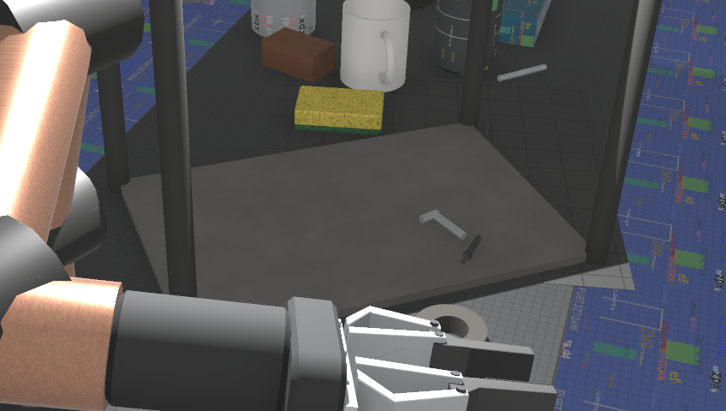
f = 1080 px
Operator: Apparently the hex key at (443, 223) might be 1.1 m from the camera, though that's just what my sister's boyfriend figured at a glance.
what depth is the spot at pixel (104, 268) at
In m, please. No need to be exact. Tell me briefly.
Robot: Approximately 0.98 m.
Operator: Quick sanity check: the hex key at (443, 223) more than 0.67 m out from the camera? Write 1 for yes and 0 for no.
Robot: 1
